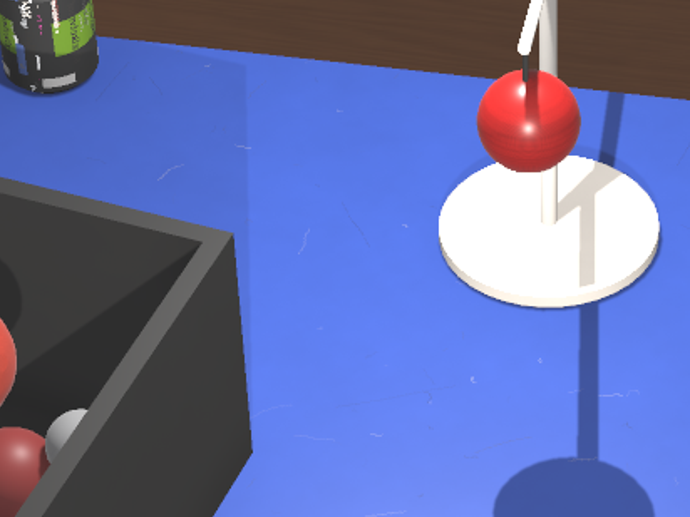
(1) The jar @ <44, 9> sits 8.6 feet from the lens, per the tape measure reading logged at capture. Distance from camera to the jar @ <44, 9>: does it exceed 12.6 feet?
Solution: no
